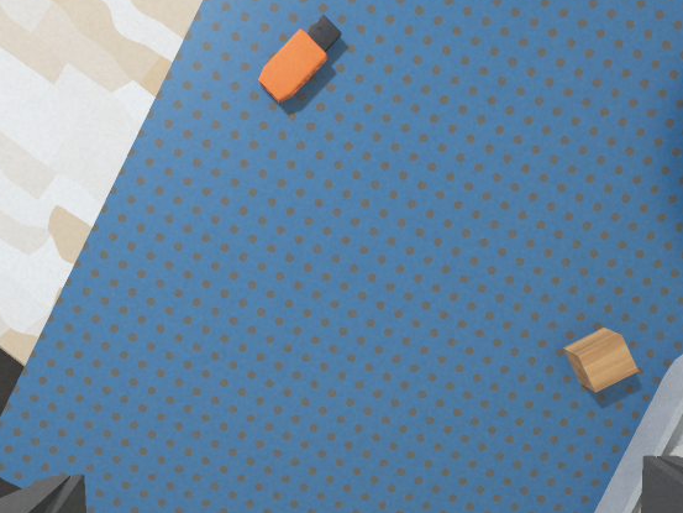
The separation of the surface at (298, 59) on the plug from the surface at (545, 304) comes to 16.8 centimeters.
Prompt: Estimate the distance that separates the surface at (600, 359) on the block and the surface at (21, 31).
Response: 31.3 centimeters

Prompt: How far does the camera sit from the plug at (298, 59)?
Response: 26.5 centimeters

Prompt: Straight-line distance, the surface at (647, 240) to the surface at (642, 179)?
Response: 3 centimeters

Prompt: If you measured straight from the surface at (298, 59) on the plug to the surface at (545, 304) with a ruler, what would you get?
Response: 16.8 centimeters

